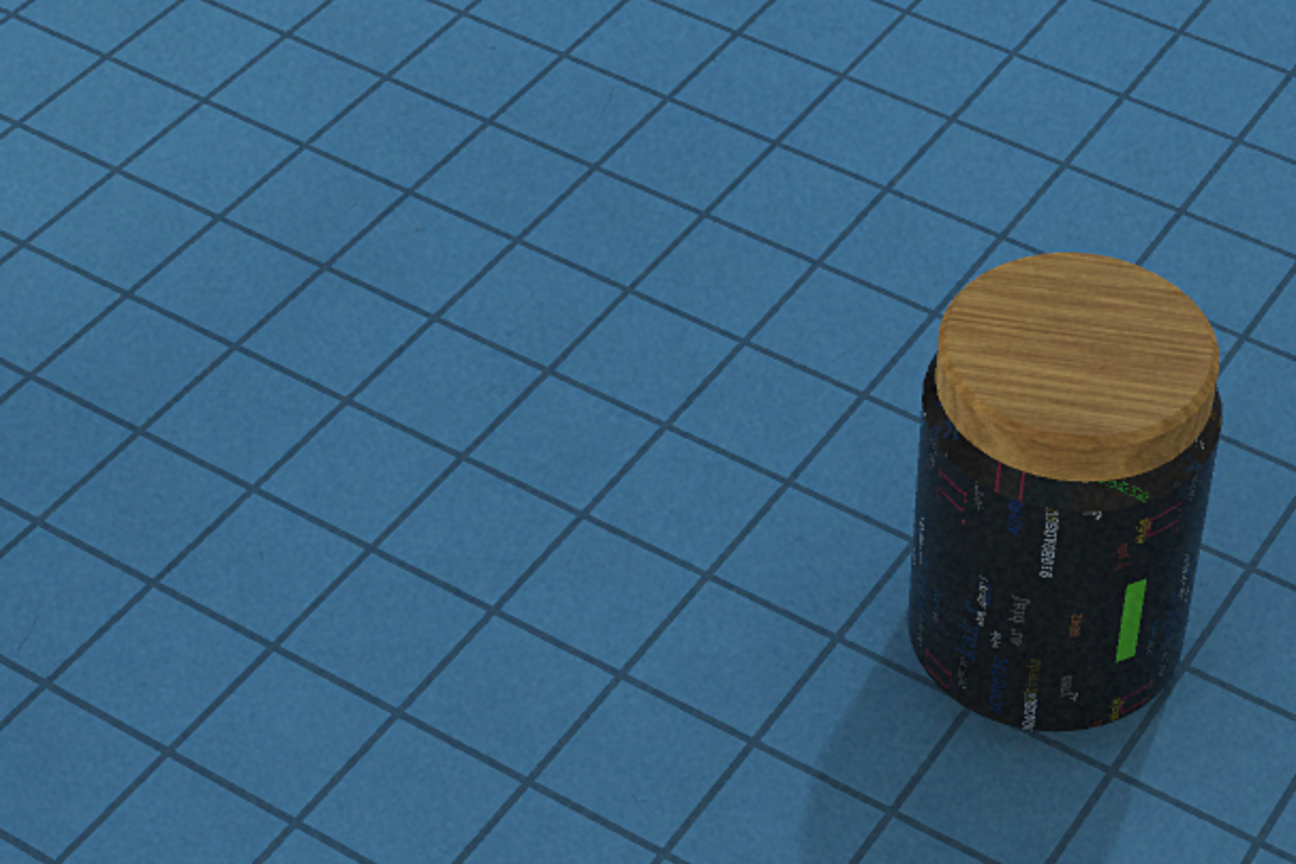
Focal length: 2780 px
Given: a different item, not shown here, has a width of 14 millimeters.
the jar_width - 69 millimeters
